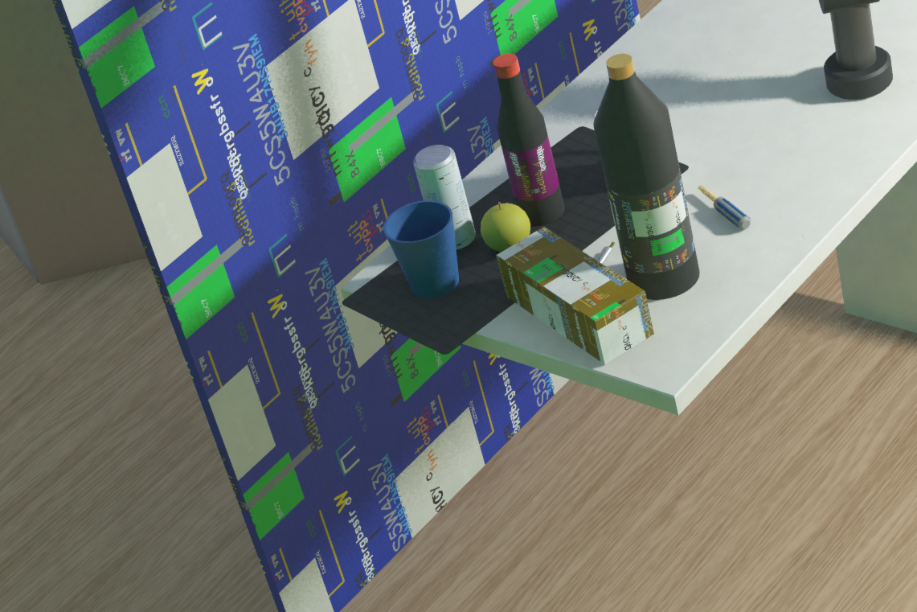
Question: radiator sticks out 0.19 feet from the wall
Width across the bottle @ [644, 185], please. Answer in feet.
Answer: 0.3 feet.

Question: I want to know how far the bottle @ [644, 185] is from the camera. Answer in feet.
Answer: 8.9 feet.

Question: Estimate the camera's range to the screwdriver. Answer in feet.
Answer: 9.5 feet.

